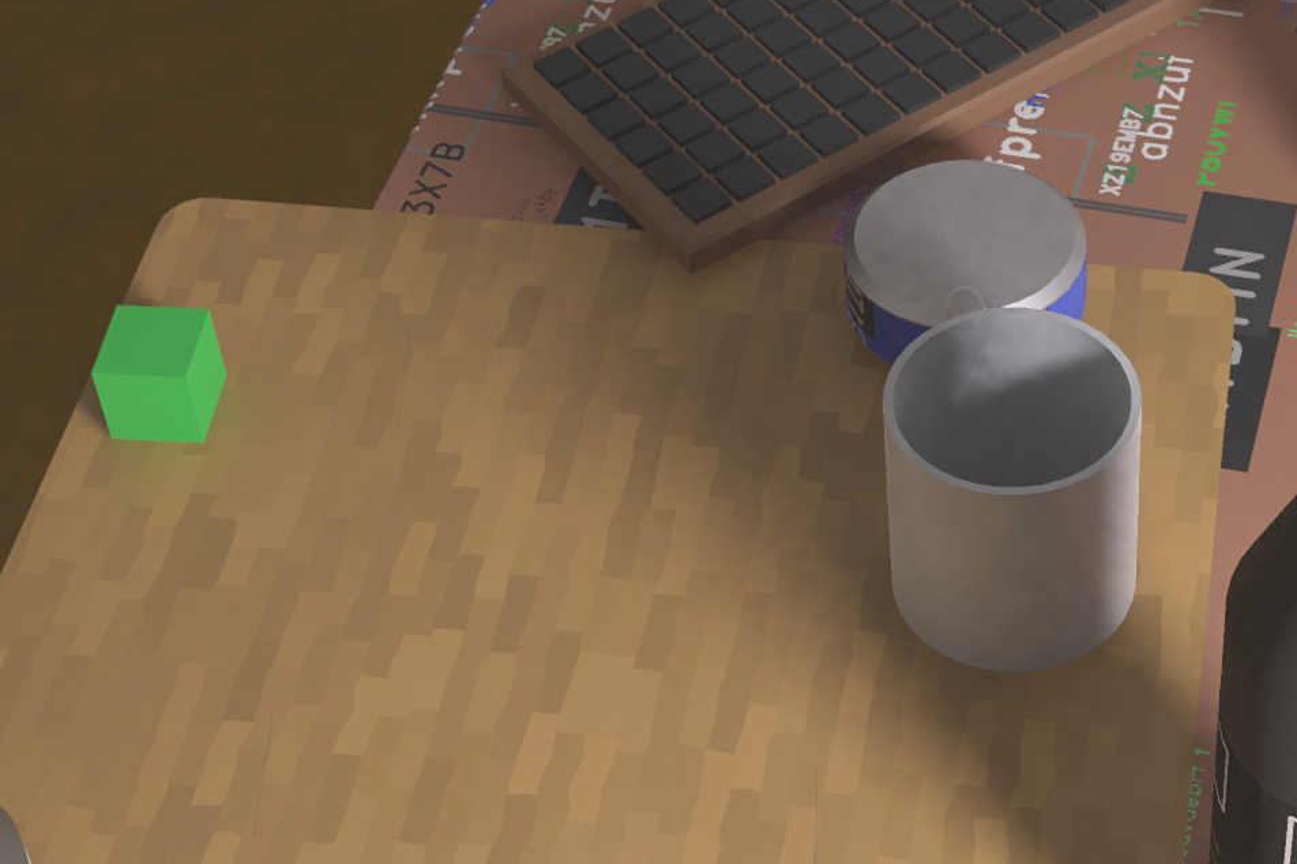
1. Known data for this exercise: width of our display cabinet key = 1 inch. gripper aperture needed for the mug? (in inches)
3
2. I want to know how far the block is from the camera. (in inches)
41.6
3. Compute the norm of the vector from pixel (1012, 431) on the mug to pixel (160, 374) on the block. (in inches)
11.4
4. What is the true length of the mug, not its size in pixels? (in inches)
4.5
